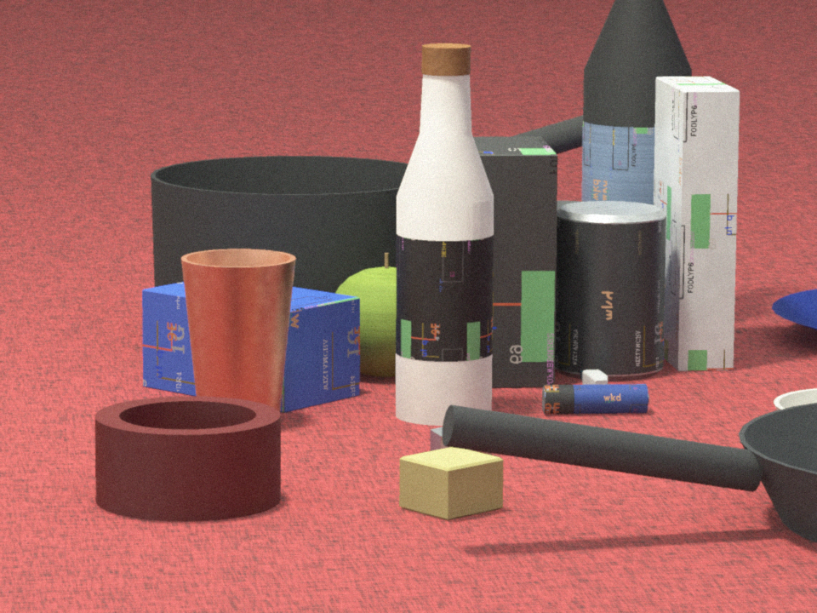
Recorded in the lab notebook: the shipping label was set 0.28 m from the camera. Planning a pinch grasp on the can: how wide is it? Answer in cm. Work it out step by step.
Distance from the camera: about 217.3 cm
Opposite edges: (555, 290), (663, 291)
Apparent size = sqrt((663 - 555)^2 + (291 - 290)^2) = 108 px
Focal length: about 3300 px
True size = distance from the camera * apparent size / focal length = 217.3 * 108 / 3300 = 7.1 cm
